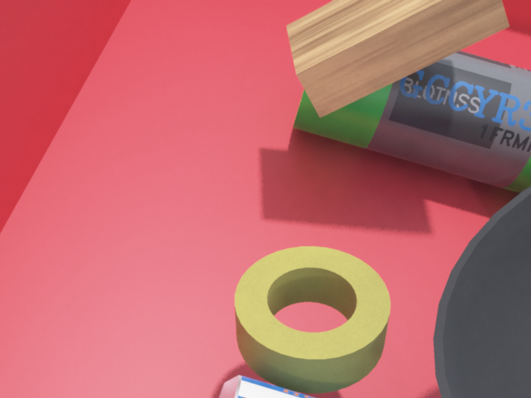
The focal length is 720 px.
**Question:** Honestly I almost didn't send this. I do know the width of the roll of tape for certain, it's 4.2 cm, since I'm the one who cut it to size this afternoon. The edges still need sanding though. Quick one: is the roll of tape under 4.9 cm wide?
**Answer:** yes

